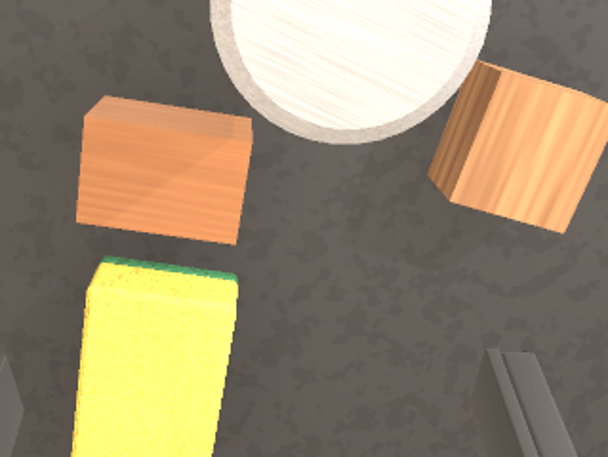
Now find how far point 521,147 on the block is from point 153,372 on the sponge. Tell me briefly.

Roughly 6.2 inches.

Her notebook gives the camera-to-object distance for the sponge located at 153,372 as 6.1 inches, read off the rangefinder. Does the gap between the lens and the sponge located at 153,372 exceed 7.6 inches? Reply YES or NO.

NO

